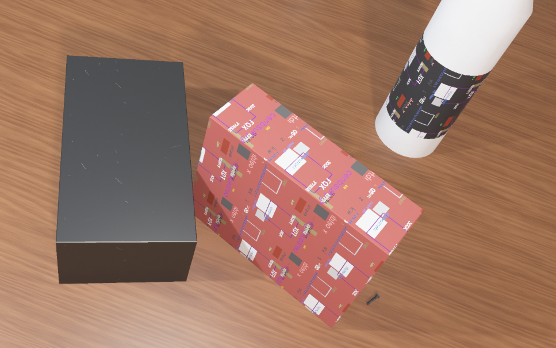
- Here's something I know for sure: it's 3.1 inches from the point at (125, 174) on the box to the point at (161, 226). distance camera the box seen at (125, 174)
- 28.9 inches
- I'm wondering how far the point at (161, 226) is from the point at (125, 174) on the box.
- 3.1 inches
